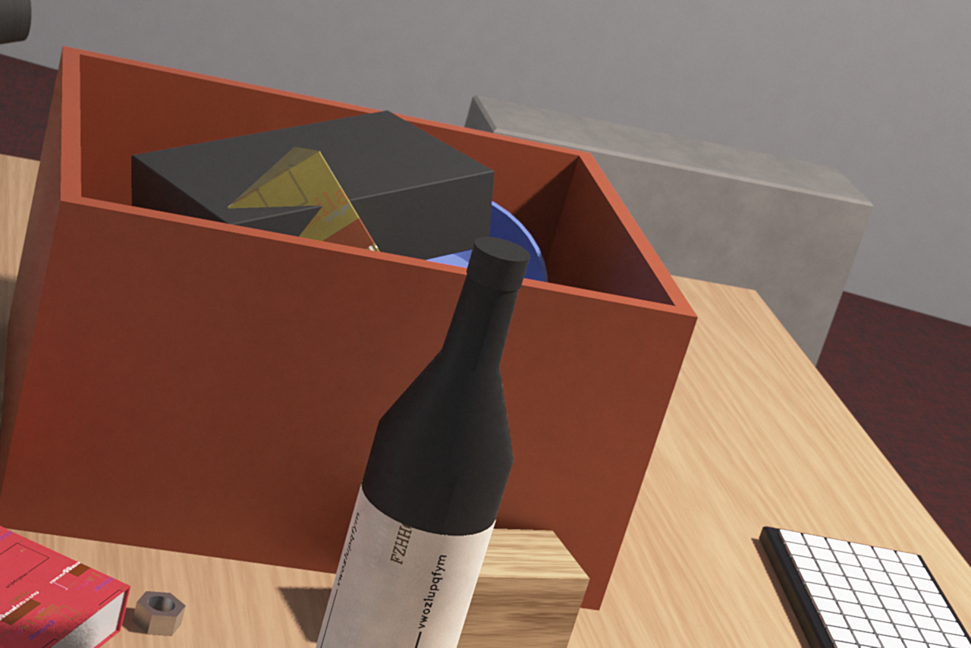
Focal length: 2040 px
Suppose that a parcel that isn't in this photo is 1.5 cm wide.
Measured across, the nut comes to 2.9 cm.
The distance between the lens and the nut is 119.2 cm.
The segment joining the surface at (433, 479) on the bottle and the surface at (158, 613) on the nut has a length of 22.4 cm.
